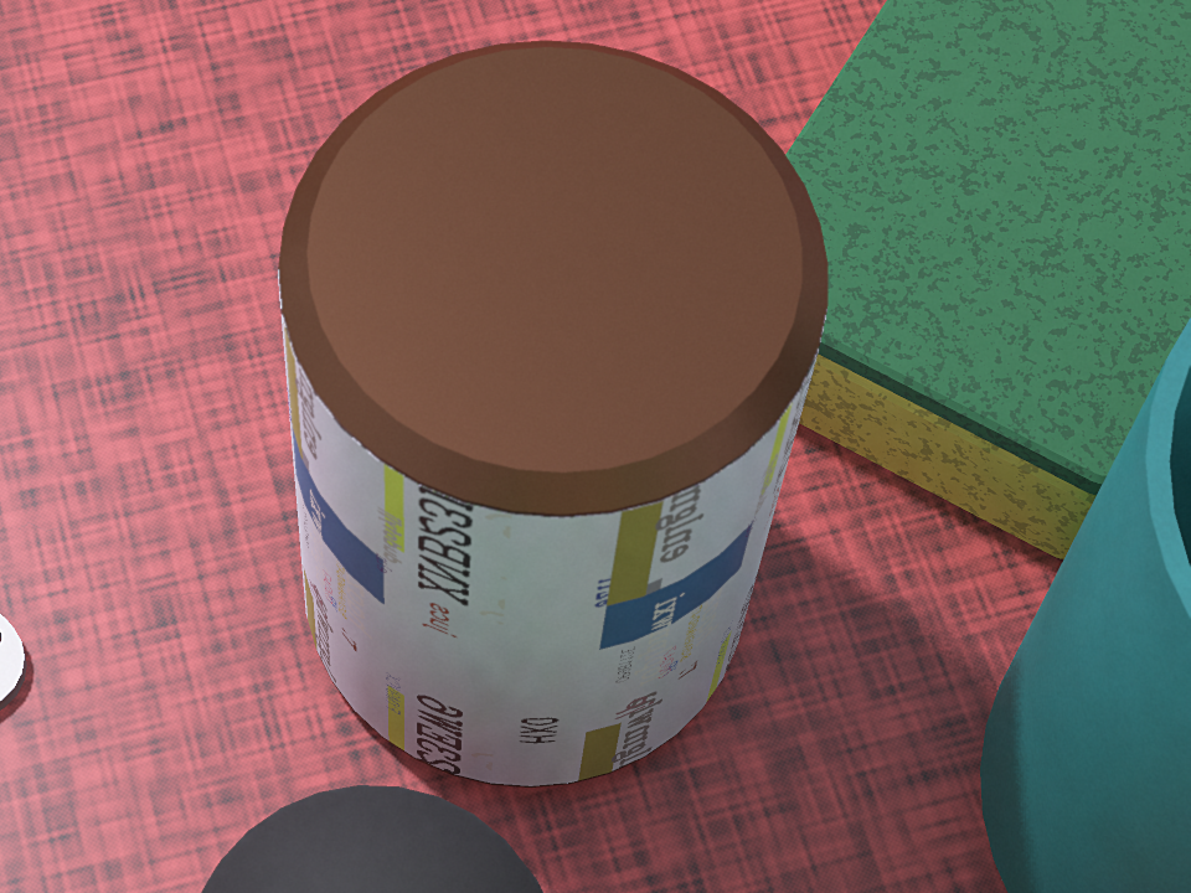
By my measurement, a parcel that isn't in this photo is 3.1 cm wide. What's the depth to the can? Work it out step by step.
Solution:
Actual size ≈ 7.2 cm
Endpoints: (292, 434), (806, 391)
Size in pixels = sqrt((806 - 292)^2 + (434 - 391)^2) = 516 px
Focal length ≈ 2730 px
Distance = focal length * actual size / size in pixels = 2730 * 7.2 / 516 = 38.1 cm
